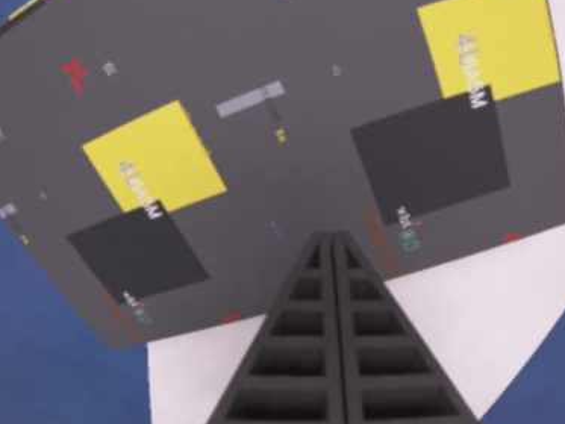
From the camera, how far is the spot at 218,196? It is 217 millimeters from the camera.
217 millimeters.
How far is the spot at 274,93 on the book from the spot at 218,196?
Straight line: 57 millimeters.
